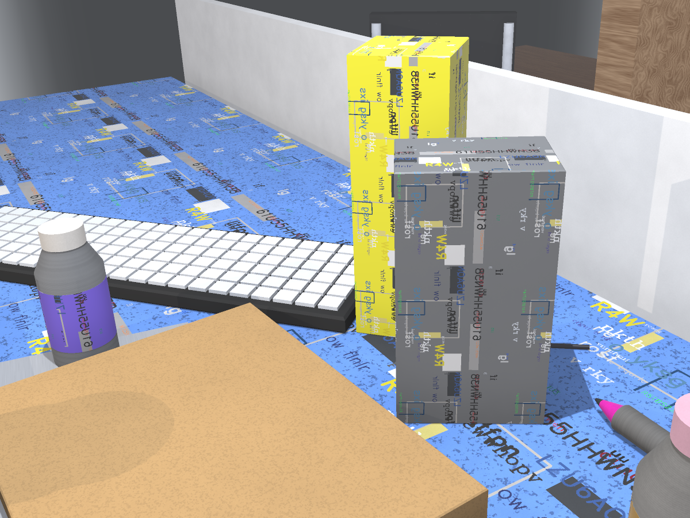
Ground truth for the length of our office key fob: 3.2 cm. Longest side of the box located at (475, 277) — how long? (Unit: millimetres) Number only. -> 175
